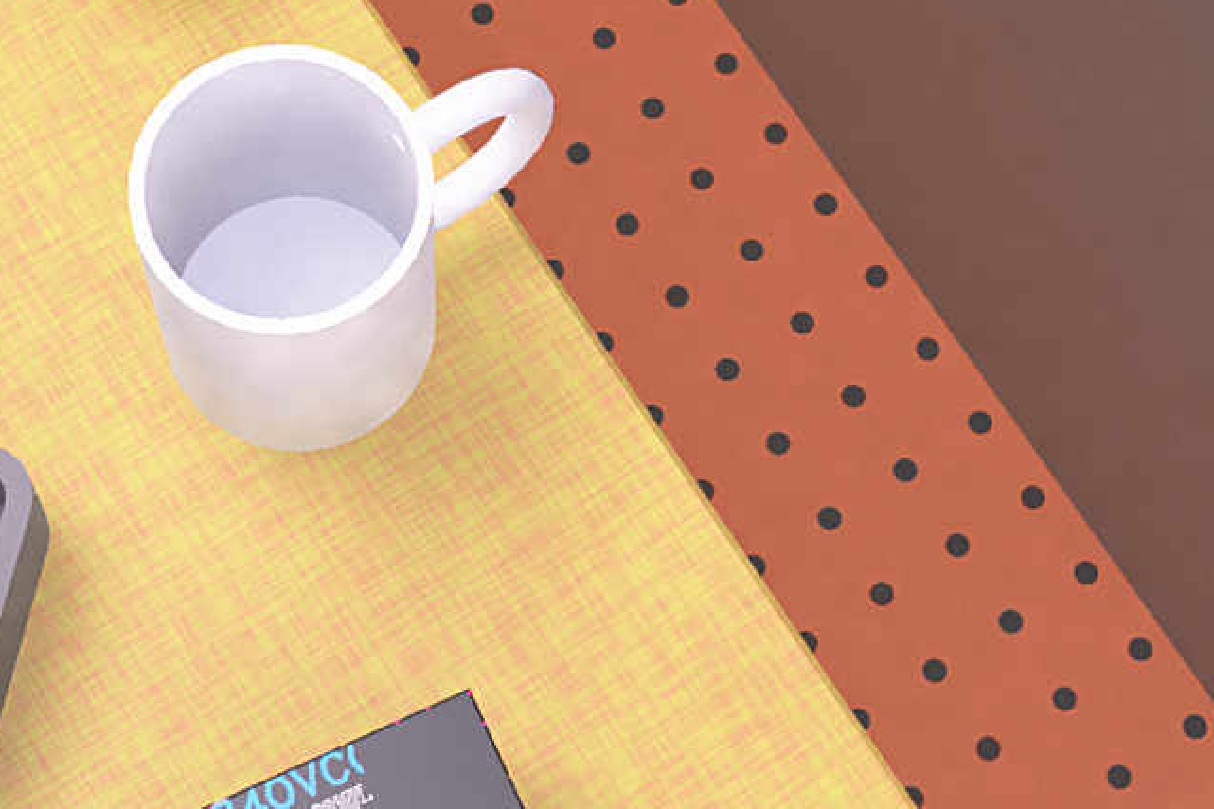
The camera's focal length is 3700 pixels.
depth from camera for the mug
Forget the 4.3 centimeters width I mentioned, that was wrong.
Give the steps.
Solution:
Actual size ≈ 7.3 cm
Opposite edges: (143, 130), (434, 281)
Apparent size = √((434 − 143)² + (281 − 130)²) = 328 px
Distance from the camera = focal length × actual size / apparent size = 3700 × 7.3 / 328 = 82.3 cm
